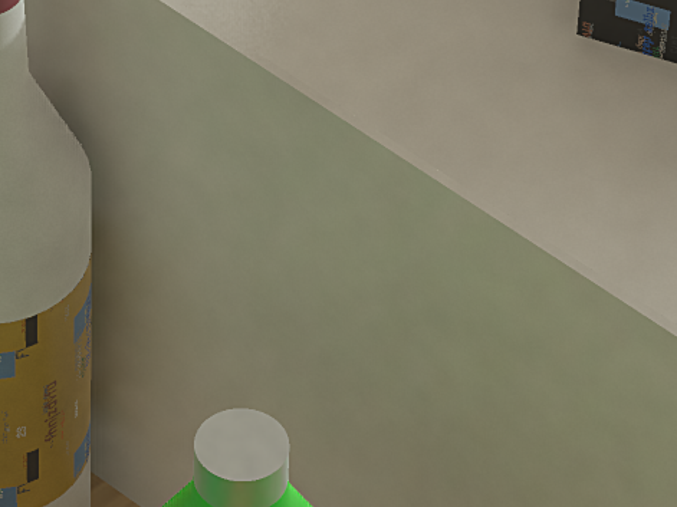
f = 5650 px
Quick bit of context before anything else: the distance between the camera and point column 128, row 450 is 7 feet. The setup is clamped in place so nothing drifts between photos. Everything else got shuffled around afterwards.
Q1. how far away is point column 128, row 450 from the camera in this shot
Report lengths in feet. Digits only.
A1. 7

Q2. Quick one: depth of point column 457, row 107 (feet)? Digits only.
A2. 6.3

